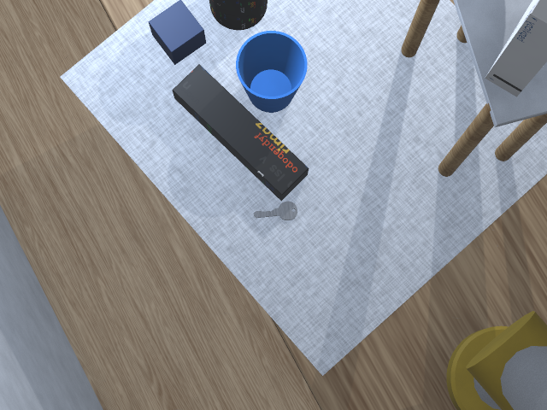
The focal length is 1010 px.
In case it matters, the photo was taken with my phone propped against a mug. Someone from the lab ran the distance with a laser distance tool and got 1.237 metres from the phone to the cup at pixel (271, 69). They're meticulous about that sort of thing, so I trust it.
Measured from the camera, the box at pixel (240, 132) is 1.188 metres away.
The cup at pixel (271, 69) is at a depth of 1.237 metres.
